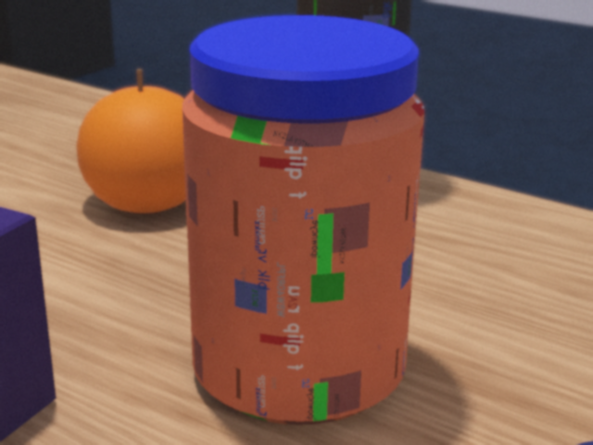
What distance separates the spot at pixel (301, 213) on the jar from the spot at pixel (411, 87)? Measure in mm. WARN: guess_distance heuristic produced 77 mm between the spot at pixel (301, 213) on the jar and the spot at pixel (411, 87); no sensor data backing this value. Around 50 mm, point to point.
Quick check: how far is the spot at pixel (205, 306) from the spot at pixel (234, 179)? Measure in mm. Approximately 50 mm.
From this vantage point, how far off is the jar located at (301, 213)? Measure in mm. It's roughly 273 mm from the lens.
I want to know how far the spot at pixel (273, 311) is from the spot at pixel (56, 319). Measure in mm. Somewhere around 119 mm.
